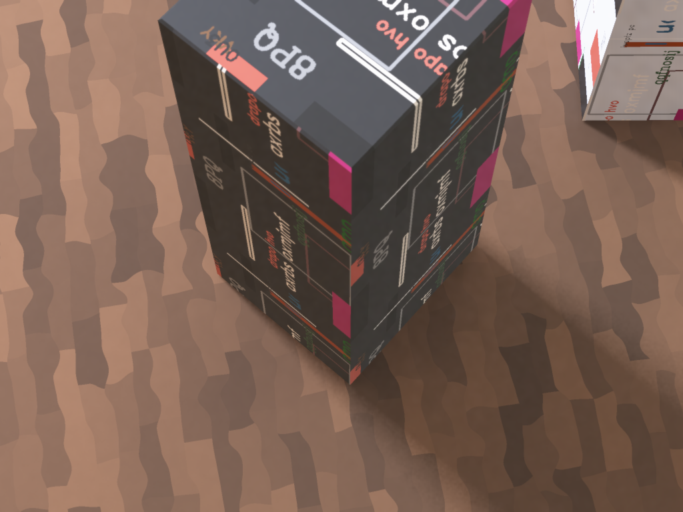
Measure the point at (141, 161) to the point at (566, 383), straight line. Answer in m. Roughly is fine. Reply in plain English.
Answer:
Straight-line distance, the point at (141, 161) to the point at (566, 383): 0.19 meters.
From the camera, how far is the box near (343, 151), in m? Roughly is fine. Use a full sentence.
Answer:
The camera is separated from the box near (343, 151) by 0.36 meters.
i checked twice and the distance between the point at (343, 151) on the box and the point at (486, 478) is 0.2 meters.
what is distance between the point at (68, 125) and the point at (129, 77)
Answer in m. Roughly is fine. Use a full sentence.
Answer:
The Euclidean distance from the point at (68, 125) to the point at (129, 77) measures 0.03 meters.
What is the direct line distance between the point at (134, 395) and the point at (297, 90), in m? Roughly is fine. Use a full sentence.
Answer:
A straight line from the point at (134, 395) to the point at (297, 90) would be 0.2 meters long.
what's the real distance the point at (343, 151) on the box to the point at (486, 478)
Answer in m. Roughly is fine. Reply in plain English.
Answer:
Straight-line distance, the point at (343, 151) on the box to the point at (486, 478): 0.2 meters.
